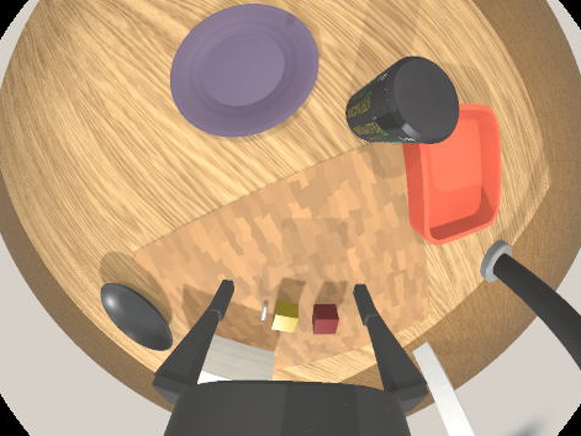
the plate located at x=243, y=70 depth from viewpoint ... 0.204 m
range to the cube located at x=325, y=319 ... 0.28 m
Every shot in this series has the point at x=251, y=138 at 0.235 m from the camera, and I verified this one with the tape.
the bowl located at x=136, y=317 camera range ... 0.34 m
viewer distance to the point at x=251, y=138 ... 0.235 m
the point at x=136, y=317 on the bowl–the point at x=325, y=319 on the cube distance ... 0.392 m
